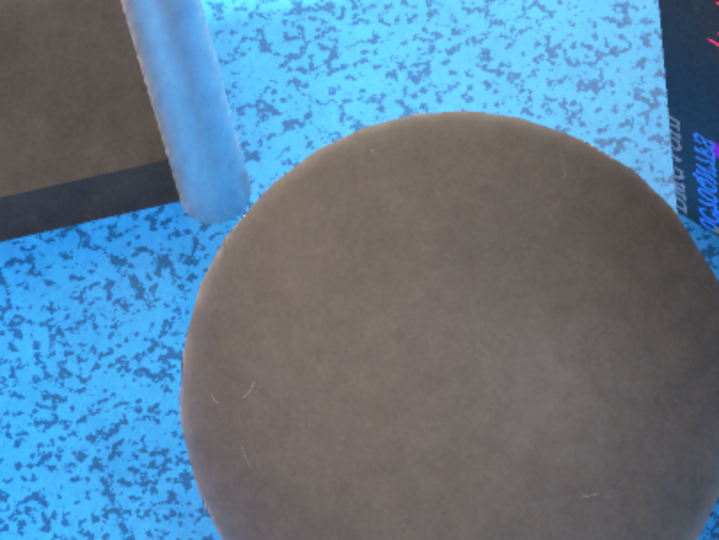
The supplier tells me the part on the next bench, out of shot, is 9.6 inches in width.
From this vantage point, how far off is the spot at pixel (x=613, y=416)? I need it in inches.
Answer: Seen from the camera, the spot at pixel (x=613, y=416) lies at a depth of 18.3 inches.
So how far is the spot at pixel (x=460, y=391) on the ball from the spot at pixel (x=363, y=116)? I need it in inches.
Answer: Going straight from the spot at pixel (x=460, y=391) on the ball to the spot at pixel (x=363, y=116) covers 3.9 inches.
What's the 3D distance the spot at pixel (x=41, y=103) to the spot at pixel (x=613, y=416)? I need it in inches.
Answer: The vector from the spot at pixel (x=41, y=103) to the spot at pixel (x=613, y=416) has a length of 4.5 inches.
